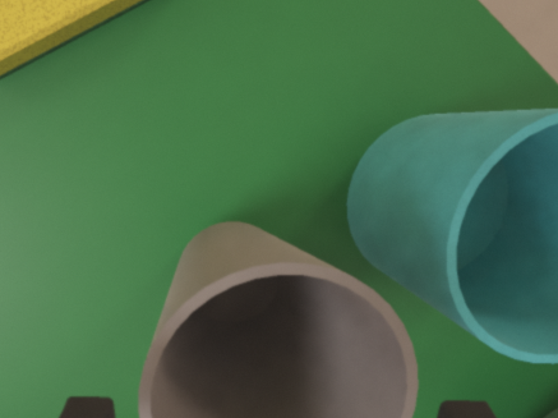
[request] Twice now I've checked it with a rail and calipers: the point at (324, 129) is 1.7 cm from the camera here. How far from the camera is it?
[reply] 1.7 cm can't be right. It looks like about 23.3 cm.
